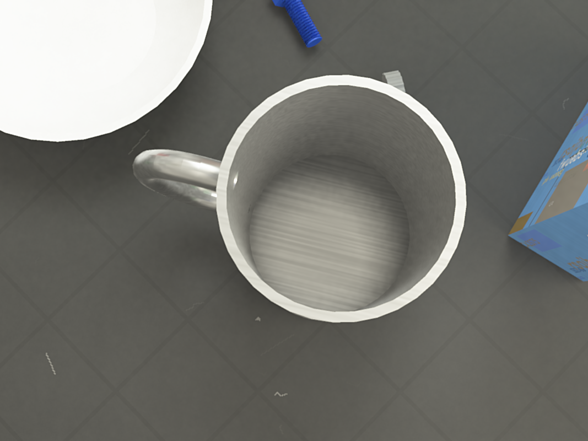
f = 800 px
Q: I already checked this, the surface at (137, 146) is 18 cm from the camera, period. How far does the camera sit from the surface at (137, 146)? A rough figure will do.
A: 18 cm
